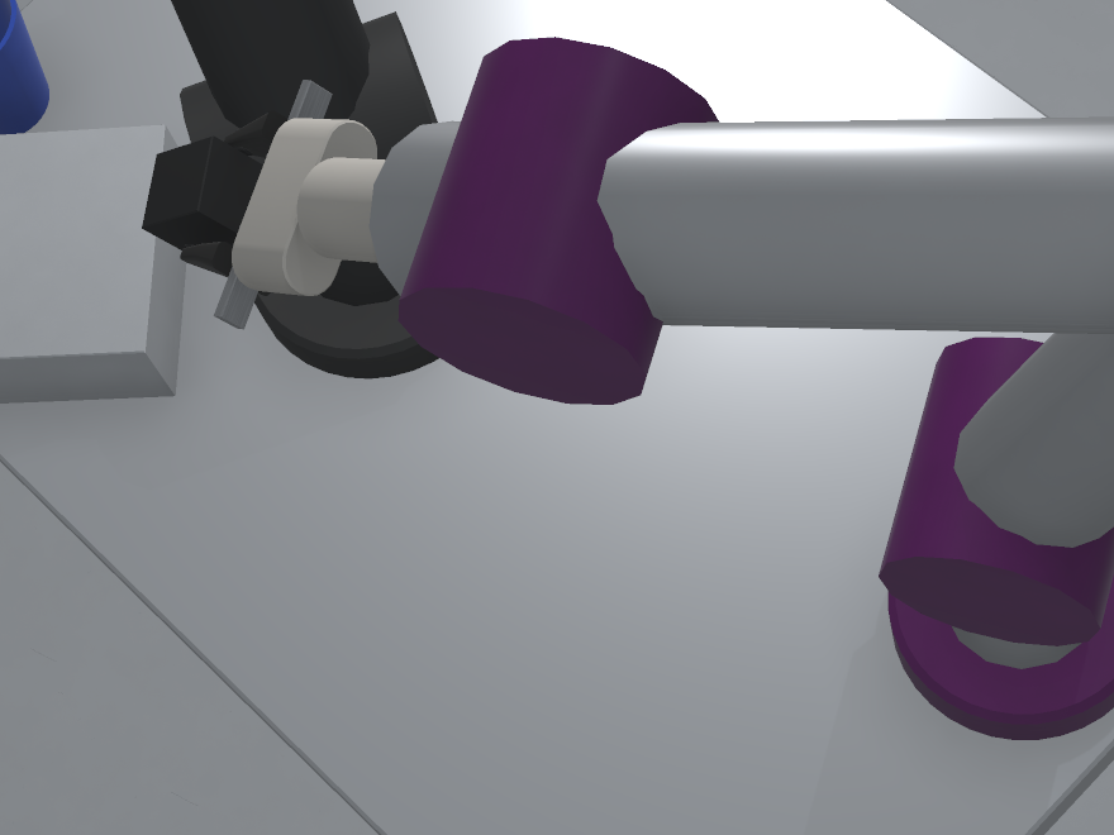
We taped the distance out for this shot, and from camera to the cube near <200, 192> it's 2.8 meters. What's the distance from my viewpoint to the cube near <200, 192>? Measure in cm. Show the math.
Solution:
Distance from the camera ≈ 280.0 cm, as given
Answer: 280.0 cm
